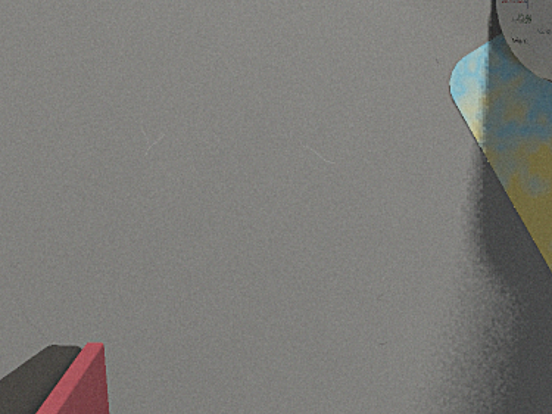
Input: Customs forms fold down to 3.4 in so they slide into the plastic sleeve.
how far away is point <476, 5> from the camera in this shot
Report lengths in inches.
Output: 11.2
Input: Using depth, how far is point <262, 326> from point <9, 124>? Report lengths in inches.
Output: 5.2
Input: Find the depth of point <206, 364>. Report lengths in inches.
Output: 12.8
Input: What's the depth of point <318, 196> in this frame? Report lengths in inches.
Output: 12
